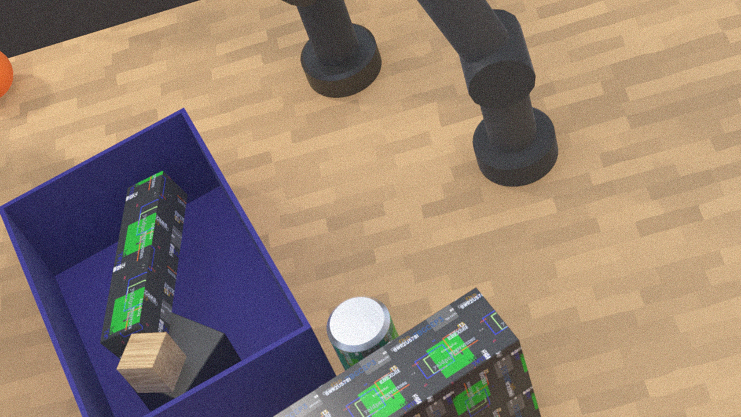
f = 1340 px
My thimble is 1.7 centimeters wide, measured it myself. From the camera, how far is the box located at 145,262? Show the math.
True size ≈ 5.7 cm
Edge pixels: (114, 260), (176, 271)
Size in the image = √((176 − 114)² + (271 − 260)²) = 63 px
Distance from the camera = focal length × true size ÷ size in the image = 1340 × 5.7 ÷ 63 = 121.2 cm
